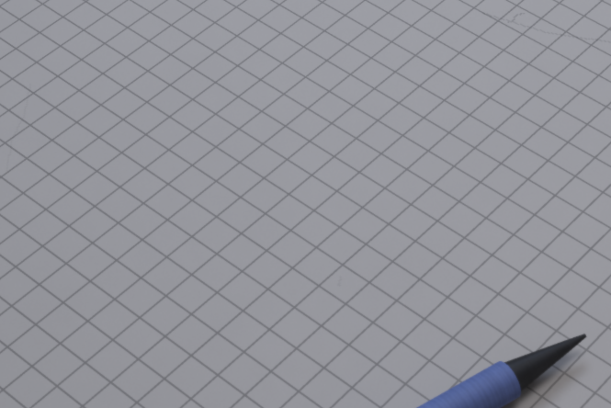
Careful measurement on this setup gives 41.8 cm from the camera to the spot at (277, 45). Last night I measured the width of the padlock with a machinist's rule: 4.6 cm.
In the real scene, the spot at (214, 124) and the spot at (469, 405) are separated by 11.5 cm, point to point.
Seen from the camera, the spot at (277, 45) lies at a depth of 41.8 cm.
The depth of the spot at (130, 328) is 35.4 cm.
